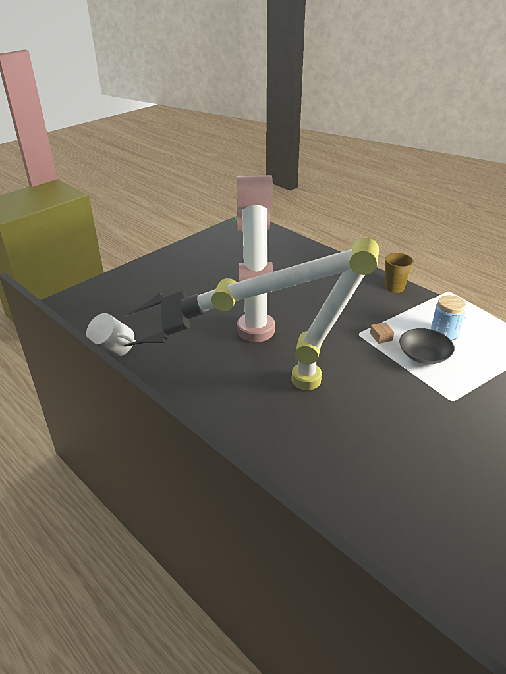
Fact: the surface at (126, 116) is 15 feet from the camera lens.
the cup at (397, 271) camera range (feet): 5
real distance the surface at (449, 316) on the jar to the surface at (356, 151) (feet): 10
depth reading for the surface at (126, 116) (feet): 15
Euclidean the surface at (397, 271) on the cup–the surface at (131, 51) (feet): 14
